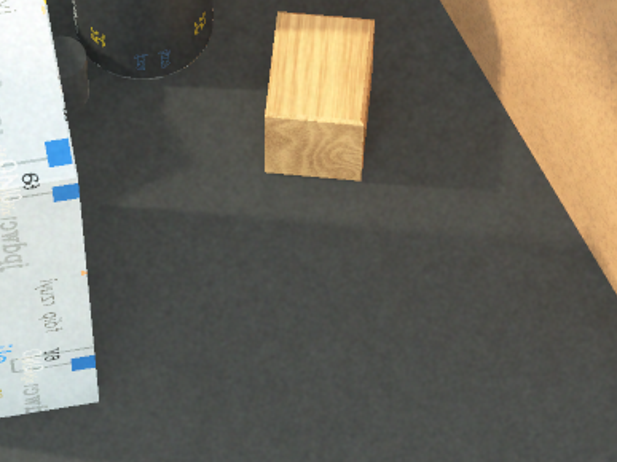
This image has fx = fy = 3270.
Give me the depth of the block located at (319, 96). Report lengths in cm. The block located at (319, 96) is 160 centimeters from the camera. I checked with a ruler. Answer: 160
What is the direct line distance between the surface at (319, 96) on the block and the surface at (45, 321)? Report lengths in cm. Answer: 19.5
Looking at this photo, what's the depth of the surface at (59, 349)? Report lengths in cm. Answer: 152.5
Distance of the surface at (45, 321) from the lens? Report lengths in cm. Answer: 149.8
